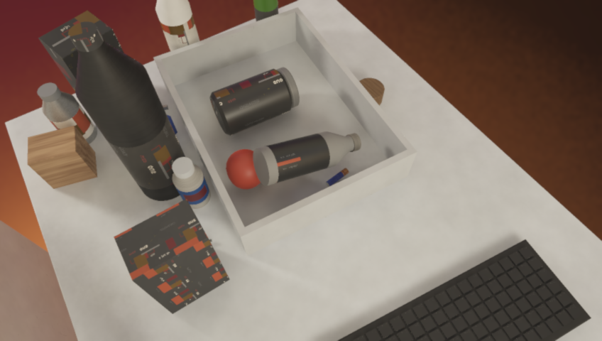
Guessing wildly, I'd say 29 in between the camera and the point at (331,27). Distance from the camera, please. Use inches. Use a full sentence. The point at (331,27) has a depth from the camera of 35.6 in.
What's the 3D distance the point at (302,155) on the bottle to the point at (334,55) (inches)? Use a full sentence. The 3D distance between the point at (302,155) on the bottle and the point at (334,55) comes to 9.5 in.
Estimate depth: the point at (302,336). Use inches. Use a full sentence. Along the camera's viewing axis, the point at (302,336) is 22.4 in out.
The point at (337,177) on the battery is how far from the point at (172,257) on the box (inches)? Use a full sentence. A straight line from the point at (172,257) on the box to the point at (337,177) on the battery would be 12.5 in long.
